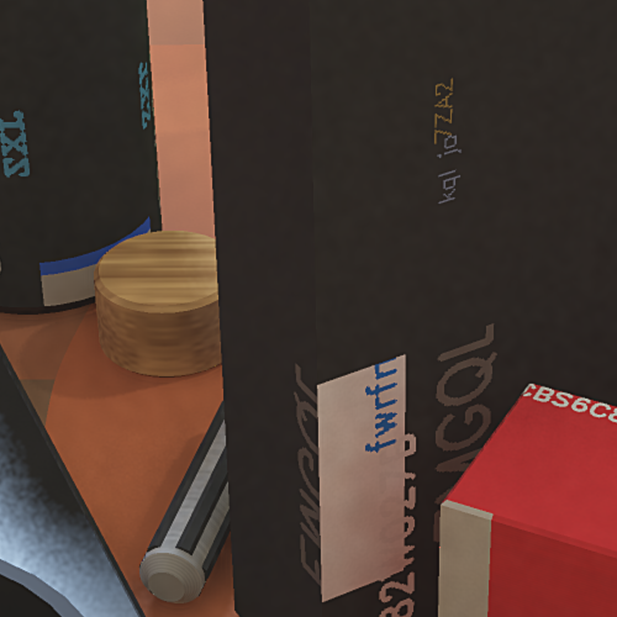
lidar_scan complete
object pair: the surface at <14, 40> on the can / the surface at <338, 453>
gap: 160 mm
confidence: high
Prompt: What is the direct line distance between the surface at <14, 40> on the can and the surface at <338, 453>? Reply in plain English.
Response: Straight-line distance, the surface at <14, 40> on the can to the surface at <338, 453>: 160 mm.

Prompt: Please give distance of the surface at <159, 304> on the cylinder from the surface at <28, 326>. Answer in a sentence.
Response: Going straight from the surface at <159, 304> on the cylinder to the surface at <28, 326> covers 47 mm.

